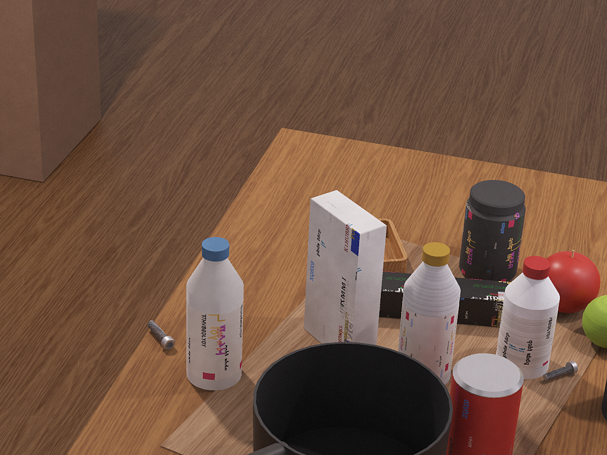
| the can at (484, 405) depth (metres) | 1.43 |
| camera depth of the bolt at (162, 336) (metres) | 1.66 |
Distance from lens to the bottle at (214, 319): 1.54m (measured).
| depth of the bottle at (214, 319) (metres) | 1.54 |
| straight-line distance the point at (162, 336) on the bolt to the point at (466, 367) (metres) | 0.39 |
